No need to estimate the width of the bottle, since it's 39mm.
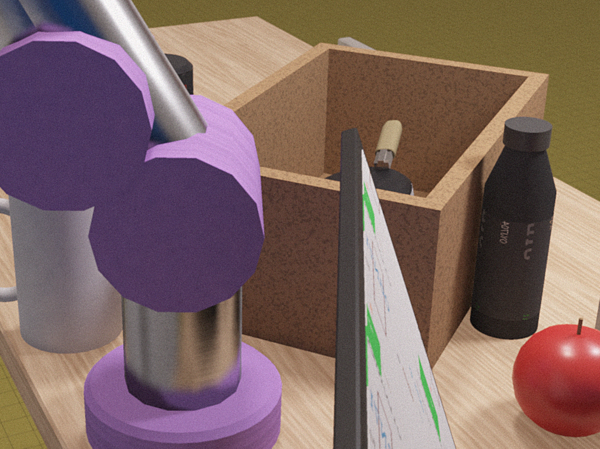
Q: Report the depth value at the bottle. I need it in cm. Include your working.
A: Physical span: about 3.9 cm, as given
Edges: (480, 223), (551, 232)
Apparent span = sqrt((551 - 480)^2 + (232 - 223)^2) = 72 px
Focal length: about 1120 px
Depth = focal length * physical span / apparent span = 1120 * 3.9 / 72 = 60.7 cm
